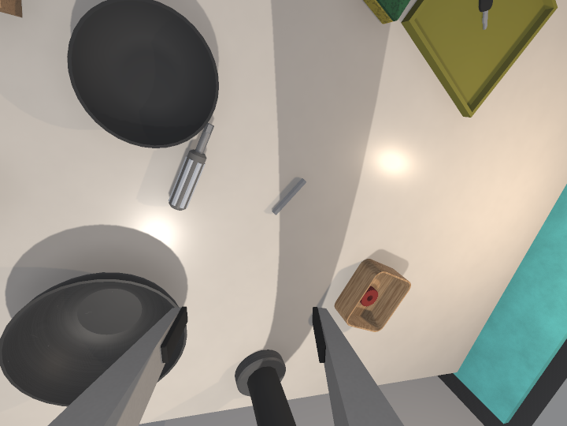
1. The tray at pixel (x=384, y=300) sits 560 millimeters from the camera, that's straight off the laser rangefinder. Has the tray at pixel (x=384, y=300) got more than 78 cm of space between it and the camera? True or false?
False
